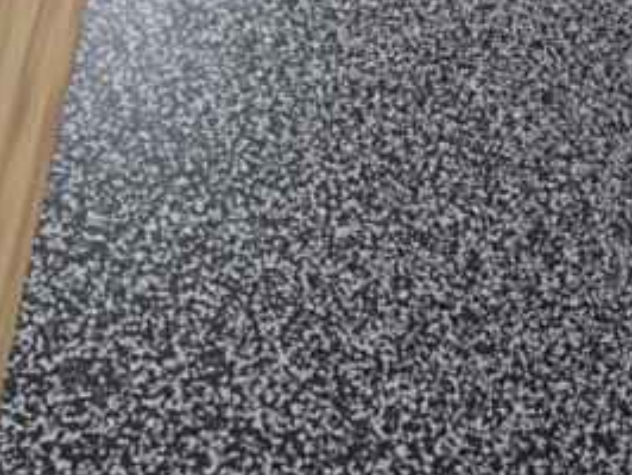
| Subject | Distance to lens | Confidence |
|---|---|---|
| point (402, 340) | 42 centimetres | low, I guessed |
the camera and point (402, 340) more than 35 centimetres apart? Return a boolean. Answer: false
